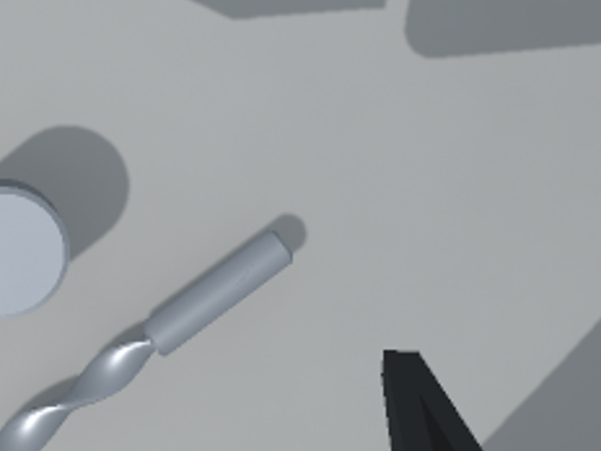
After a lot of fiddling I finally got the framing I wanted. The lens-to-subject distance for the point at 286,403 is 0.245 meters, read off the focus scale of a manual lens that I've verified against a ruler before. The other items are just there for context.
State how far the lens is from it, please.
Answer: 0.245 meters.
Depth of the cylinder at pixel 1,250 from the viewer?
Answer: About 0.204 meters.
